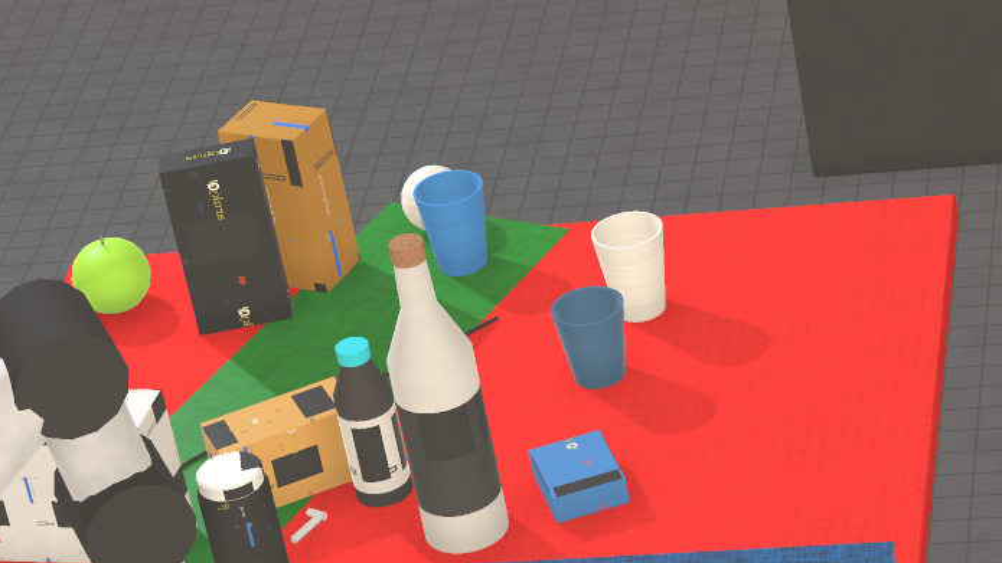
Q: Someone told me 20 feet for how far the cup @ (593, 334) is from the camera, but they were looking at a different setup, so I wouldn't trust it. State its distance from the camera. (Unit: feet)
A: 11.9 feet
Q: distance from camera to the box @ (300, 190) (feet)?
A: 12.7 feet
